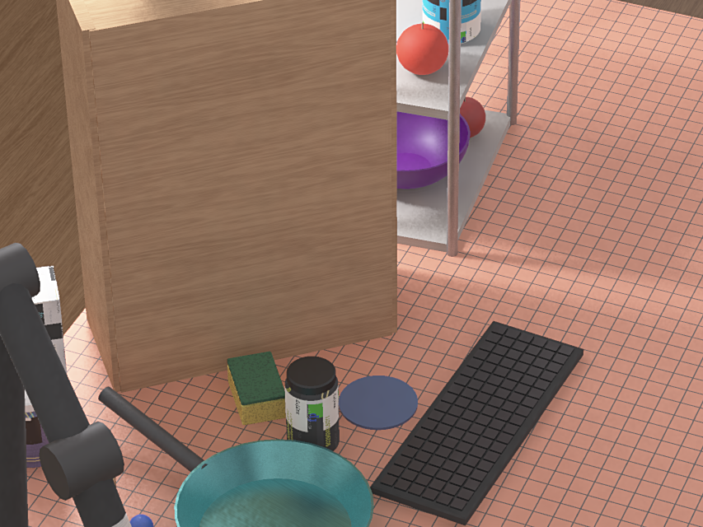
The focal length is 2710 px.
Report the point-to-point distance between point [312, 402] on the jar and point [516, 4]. 2.6 feet
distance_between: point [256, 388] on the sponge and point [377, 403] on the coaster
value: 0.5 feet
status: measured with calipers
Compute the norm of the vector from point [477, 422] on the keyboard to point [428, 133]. 1.9 feet
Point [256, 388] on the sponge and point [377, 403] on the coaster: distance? 0.5 feet
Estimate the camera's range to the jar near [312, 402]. 10.5 feet
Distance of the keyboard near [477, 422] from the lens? 10.8 feet
